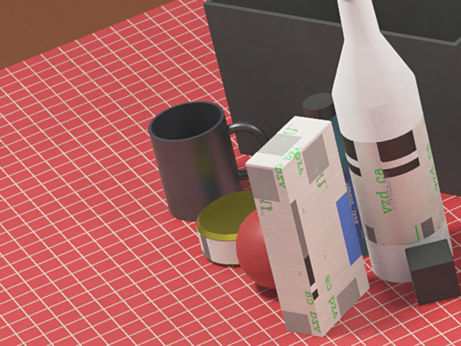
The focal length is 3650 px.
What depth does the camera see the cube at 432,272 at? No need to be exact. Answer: Depth: 11 feet.
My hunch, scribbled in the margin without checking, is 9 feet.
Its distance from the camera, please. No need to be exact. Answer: 11 feet.
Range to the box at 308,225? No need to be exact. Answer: Roughly 11 feet from the viewpoint.
